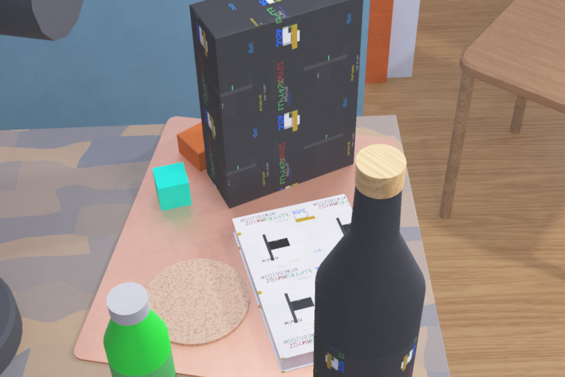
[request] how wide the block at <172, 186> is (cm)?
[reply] Approx. 3.4 cm
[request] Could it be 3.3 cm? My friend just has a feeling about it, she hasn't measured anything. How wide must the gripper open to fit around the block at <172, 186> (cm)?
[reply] Approx. 3.4 cm
